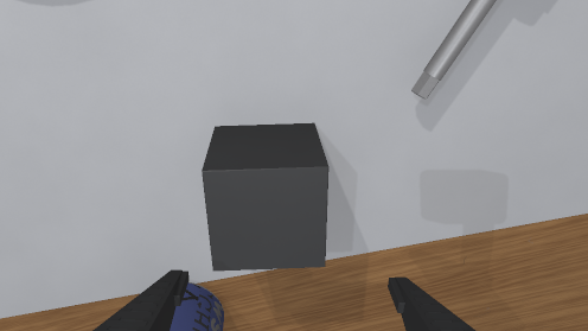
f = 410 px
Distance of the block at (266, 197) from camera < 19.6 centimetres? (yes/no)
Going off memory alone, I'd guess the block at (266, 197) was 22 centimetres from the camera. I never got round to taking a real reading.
yes
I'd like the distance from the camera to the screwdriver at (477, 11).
17 centimetres
